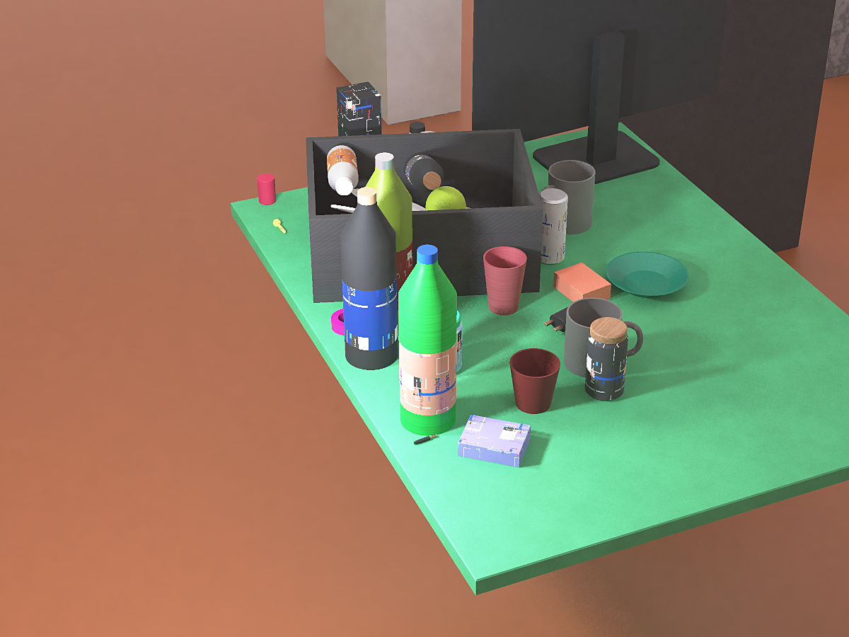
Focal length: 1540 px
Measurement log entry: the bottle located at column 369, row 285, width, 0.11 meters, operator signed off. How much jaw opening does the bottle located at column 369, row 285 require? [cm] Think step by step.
Physical size = 11.0 cm (your figure)
There's nothing to calculate: the width is 11.0 cm.
